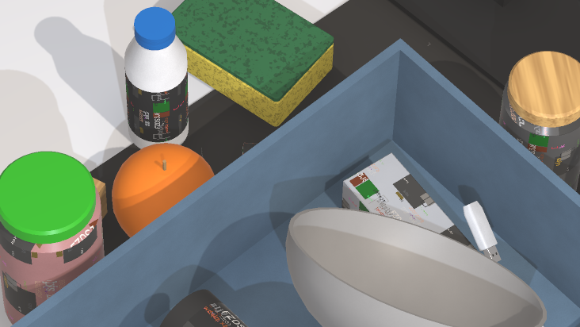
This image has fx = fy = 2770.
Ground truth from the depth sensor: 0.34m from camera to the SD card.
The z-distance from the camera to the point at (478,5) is 2.19m.
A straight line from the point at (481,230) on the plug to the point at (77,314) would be 0.3m long.
